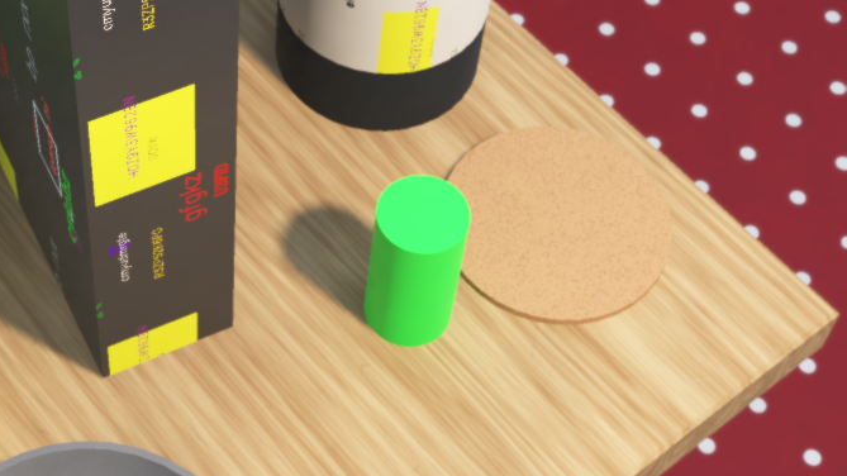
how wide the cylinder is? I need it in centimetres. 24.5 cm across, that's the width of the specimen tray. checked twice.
I'd say 3.3 cm.
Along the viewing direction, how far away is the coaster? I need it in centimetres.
Somewhere near 77.7 cm.
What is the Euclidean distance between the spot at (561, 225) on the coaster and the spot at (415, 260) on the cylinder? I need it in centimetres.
I get 10.4 cm.
